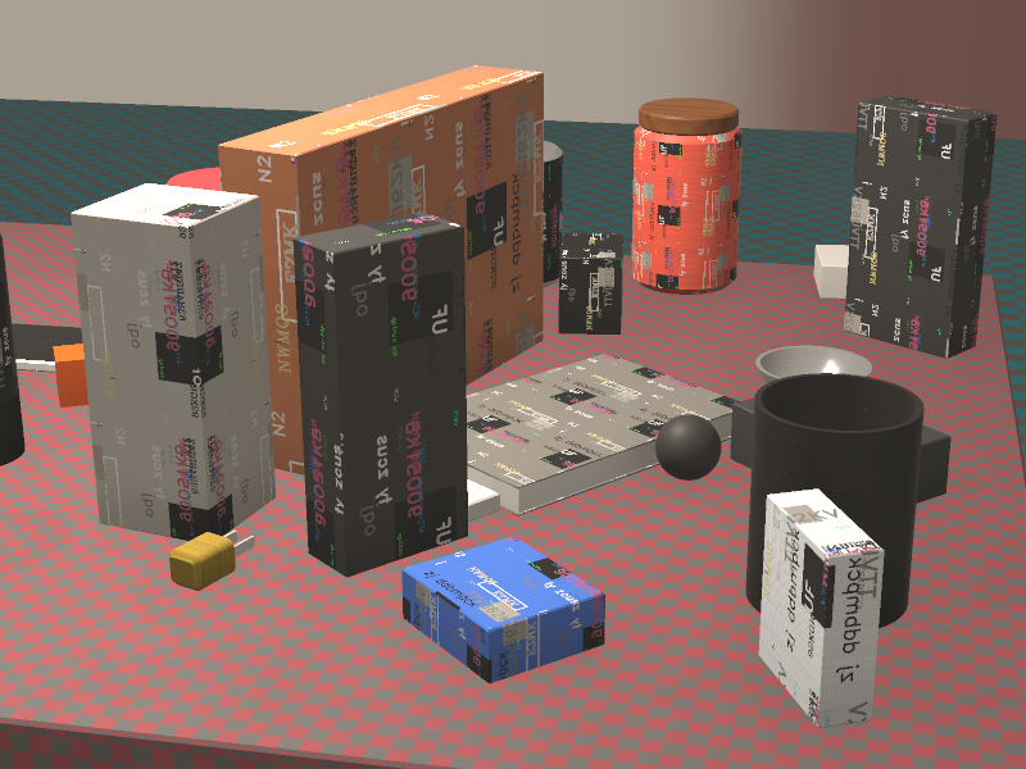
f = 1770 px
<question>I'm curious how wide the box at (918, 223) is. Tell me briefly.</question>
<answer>9.8cm</answer>
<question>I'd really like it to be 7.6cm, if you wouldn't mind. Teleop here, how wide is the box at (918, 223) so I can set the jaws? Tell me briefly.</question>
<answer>About 9.8cm.</answer>
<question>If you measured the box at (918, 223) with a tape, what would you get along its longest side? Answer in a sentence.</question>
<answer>I make the box at (918, 223) about 17.8cm.</answer>
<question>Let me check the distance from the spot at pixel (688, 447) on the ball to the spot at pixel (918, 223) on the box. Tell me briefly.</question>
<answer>approx 32.1cm</answer>
